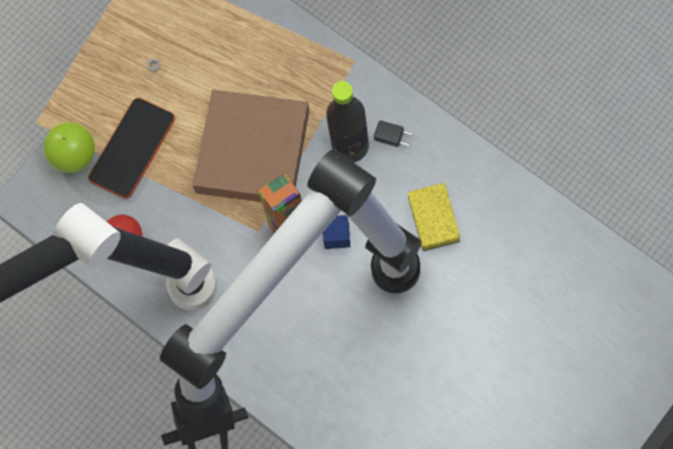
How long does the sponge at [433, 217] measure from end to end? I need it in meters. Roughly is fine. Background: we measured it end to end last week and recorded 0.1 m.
0.1 m
